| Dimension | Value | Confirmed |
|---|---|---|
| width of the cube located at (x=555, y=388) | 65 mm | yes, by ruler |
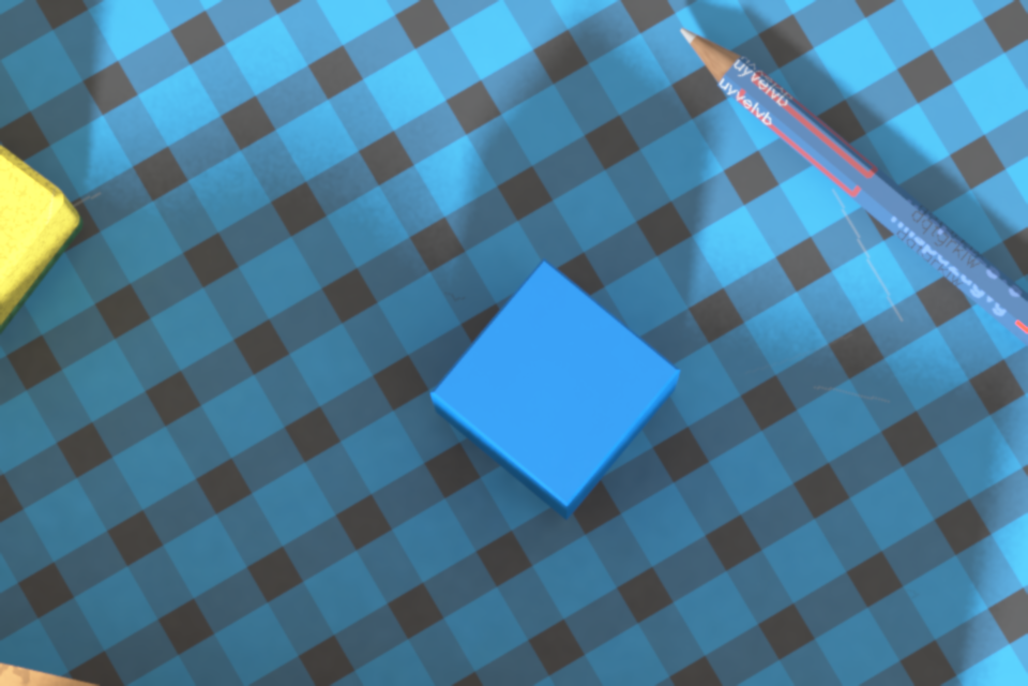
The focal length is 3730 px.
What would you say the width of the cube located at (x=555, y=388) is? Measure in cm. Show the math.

True size = 6.5 cm (as stated)
No estimate is needed, so the answer is 6.5 cm.
